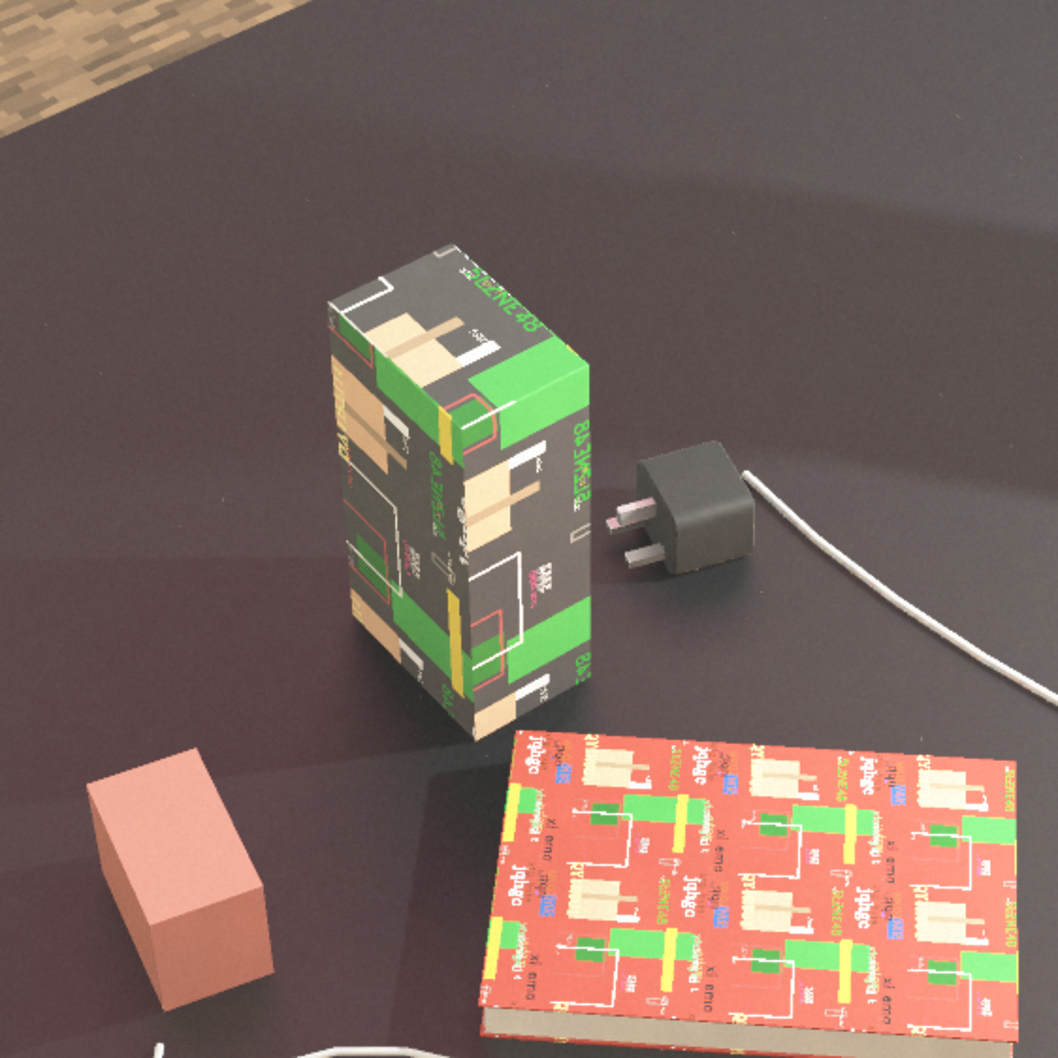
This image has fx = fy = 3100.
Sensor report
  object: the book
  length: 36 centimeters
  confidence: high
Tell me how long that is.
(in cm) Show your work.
Real size ≈ 36.0 cm, as given
Answer: 36.0 cm
